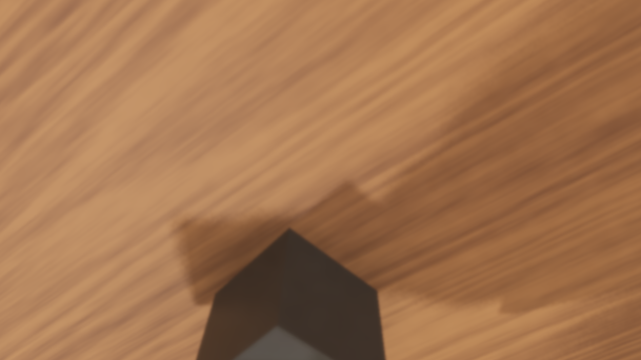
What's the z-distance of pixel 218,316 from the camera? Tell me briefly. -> Estimated at 126 mm.
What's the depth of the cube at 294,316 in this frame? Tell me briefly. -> Maybe 102 mm.
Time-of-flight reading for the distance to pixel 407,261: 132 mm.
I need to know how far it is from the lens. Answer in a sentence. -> That's given as 132 mm.
